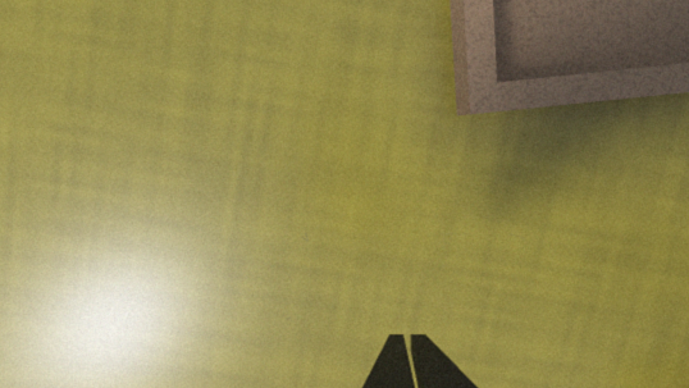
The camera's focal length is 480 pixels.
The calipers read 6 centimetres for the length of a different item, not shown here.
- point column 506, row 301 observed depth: 16 centimetres.
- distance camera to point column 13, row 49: 15 centimetres.
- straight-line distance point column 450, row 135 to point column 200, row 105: 8 centimetres.
